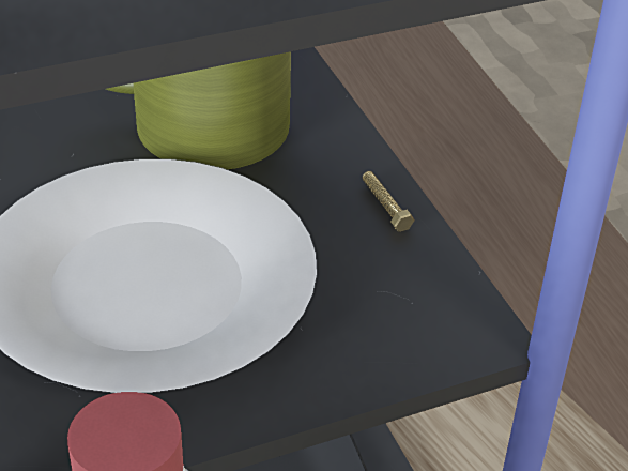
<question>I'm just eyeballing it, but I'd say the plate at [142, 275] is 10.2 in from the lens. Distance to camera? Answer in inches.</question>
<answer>approx. 21 in</answer>
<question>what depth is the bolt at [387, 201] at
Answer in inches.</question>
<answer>approx. 22.5 in</answer>
